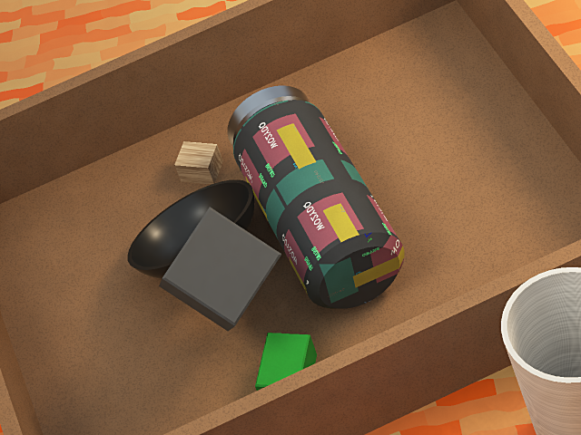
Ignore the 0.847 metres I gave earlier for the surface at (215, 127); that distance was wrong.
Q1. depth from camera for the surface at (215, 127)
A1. Approx. 1.022 metres

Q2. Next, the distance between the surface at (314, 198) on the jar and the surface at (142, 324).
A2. Approx. 0.143 metres

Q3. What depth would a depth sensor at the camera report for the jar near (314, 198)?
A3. Approx. 0.88 metres

